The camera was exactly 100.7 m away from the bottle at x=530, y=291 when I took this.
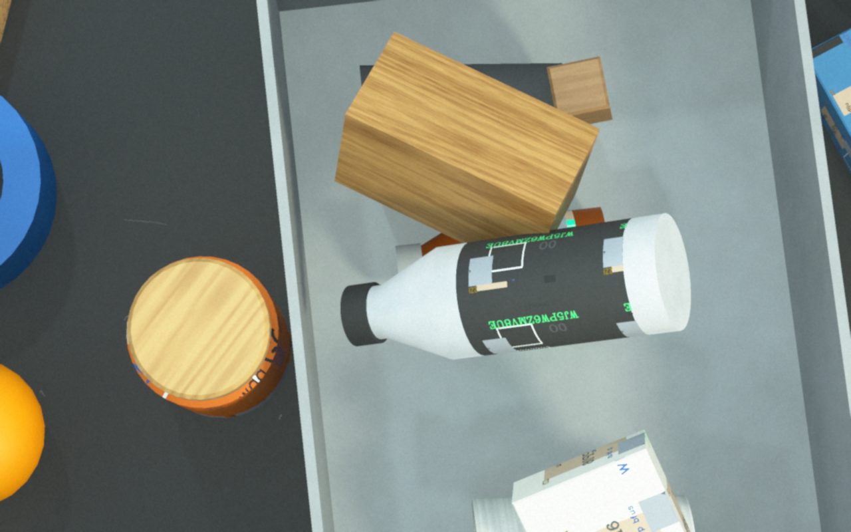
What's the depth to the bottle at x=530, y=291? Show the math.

100.7 m can't be right, so I'll go by the picture.
Real size: about 5.4 cm
Endpoints: (506, 236), (522, 350)
Size in the image = sqrt((522 - 506)^2 + (350 - 236)^2) = 115 px
Focal length: about 2160 px
Distance = focal length * real size / size in the image = 2160 * 5.4 / 115 = 101.4 cm
